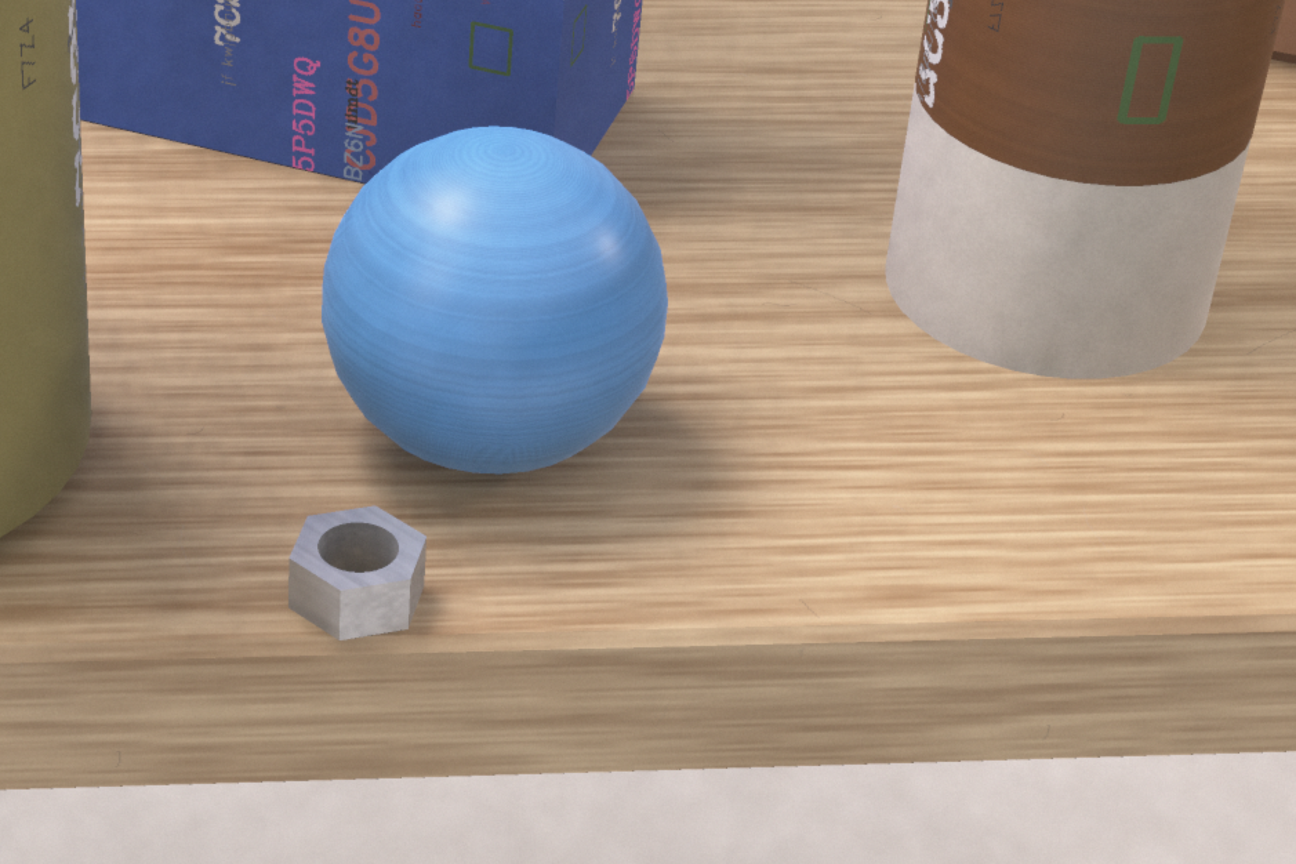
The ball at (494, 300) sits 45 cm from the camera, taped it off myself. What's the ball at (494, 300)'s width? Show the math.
Distance = 45.0 cm (as stated)
Opposite edges: (322, 300), (667, 300)
Apparent span = 667 − 322 = 345 px
Focal length ≈ 2800 px
Real span = distance × apparent span ÷ focal length = 45.0 × 345 ÷ 2800 = 5.5 cm
